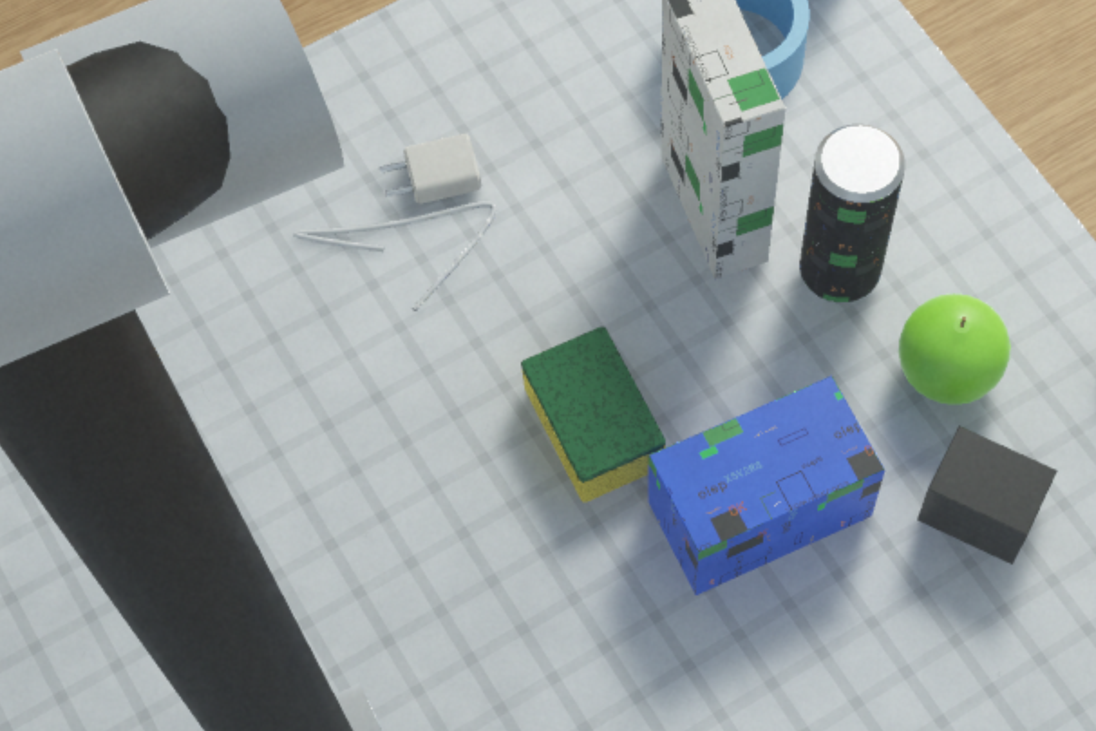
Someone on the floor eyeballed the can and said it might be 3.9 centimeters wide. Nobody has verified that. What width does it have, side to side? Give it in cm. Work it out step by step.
Distance ≈ 114.6 cm
Opposite edges: (809, 205), (892, 221)
Apparent span = √((892 - 809)² + (221 - 205)²) = 85 px
Focal length ≈ 1930 px
True span = distance × apparent span / focal length = 114.6 × 85 / 1930 = 5.0 cm
